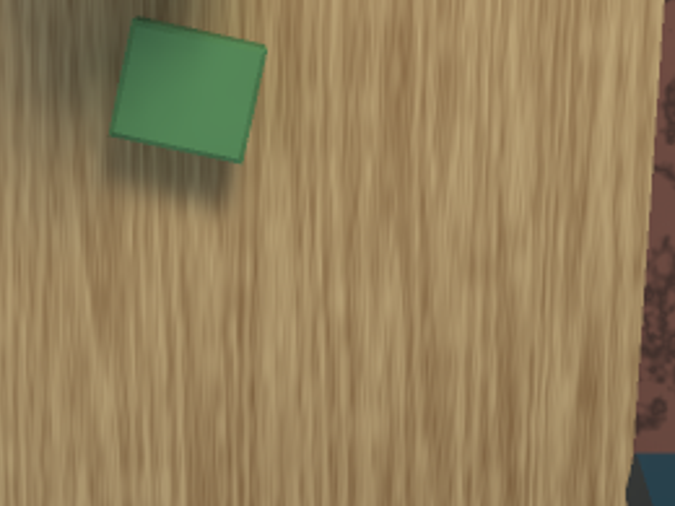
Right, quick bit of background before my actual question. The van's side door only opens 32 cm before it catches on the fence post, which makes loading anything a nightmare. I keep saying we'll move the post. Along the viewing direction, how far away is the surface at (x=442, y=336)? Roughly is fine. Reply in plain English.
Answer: About 32 cm.
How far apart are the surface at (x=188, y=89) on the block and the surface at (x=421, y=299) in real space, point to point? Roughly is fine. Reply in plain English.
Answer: Around 9 cm.
